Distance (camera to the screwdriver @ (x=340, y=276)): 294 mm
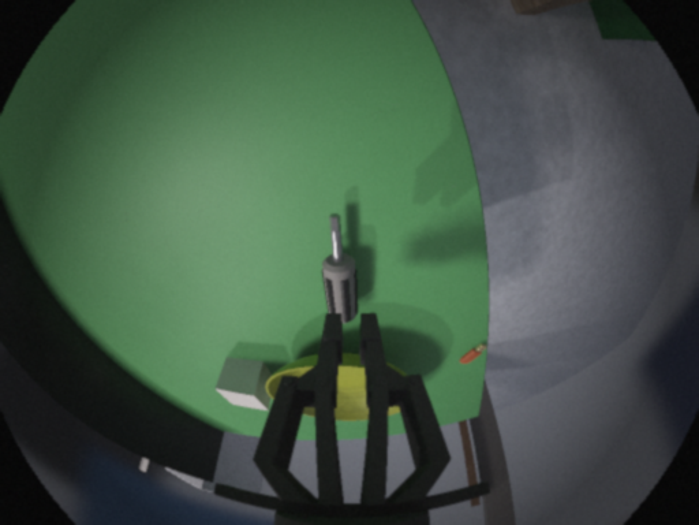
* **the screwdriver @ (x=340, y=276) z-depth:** 294 mm.
